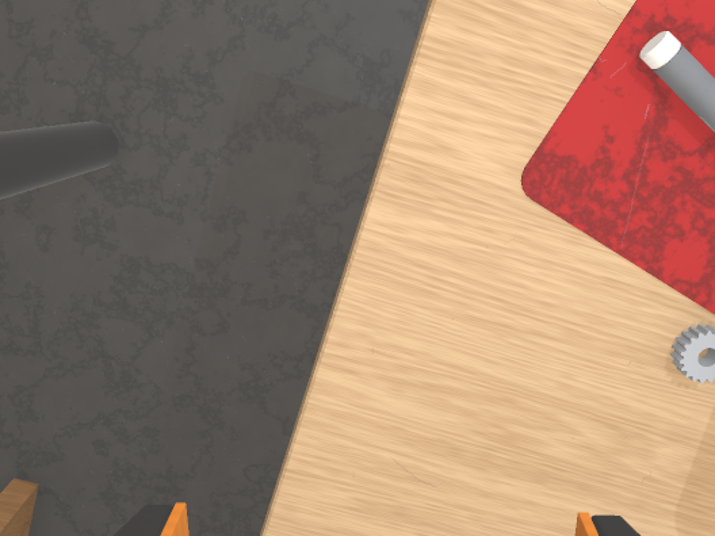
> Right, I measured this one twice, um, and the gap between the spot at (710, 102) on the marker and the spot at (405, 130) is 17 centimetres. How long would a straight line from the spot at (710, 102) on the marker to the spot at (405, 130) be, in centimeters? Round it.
17 centimetres
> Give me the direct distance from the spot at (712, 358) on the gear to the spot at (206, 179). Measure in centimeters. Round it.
100 centimetres
